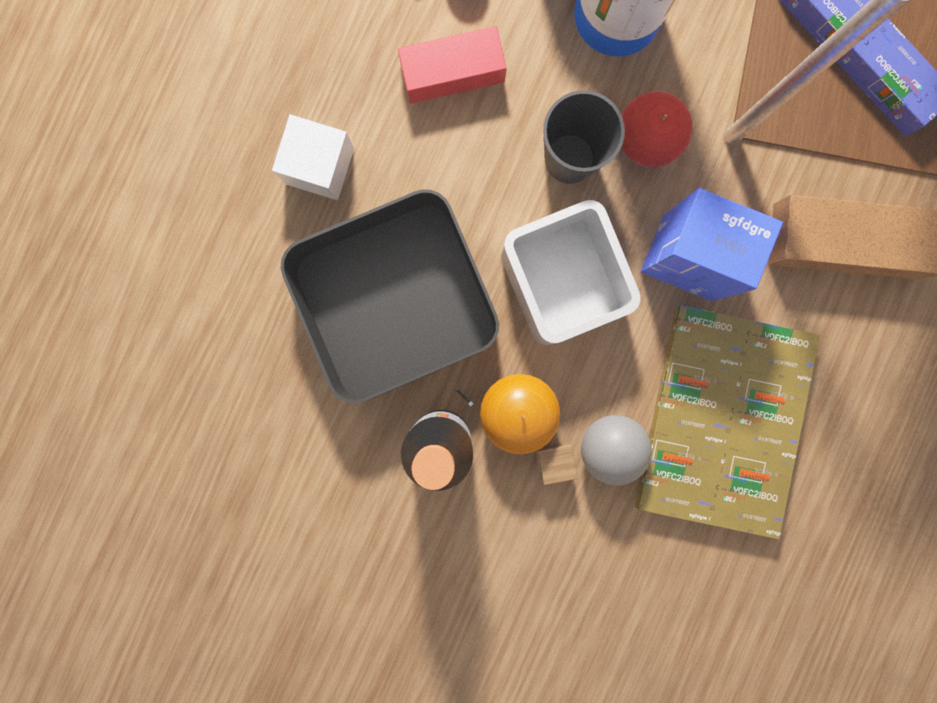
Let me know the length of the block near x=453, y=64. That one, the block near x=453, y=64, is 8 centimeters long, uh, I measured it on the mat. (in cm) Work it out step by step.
Real span = 8.0 cm (from the question)
Answer: 8.0 cm
